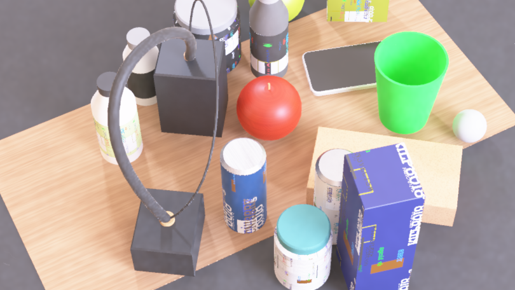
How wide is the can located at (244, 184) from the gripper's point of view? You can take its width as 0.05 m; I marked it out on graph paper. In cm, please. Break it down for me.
True size = 5.0 cm (as stated)
There's nothing to calculate: the width is 5.0 cm.
